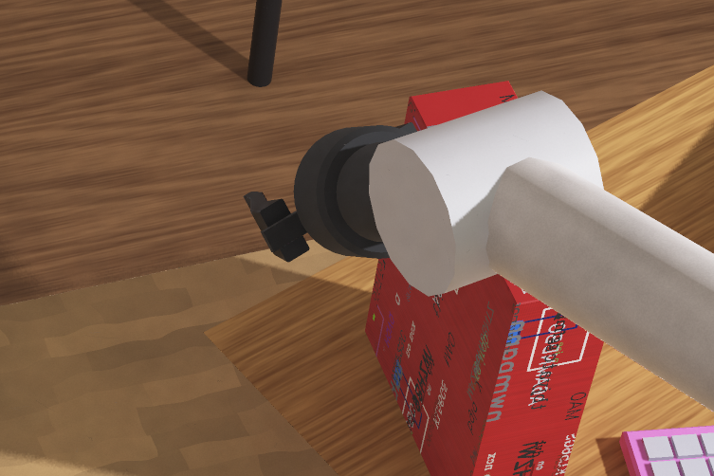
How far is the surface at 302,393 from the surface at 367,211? 18.3 inches
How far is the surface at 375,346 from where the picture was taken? 62.1 inches
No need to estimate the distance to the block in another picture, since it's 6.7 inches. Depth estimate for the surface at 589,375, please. 55.7 inches
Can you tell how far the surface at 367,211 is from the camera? 43.3 inches
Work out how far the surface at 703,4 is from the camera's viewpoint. 117.5 inches
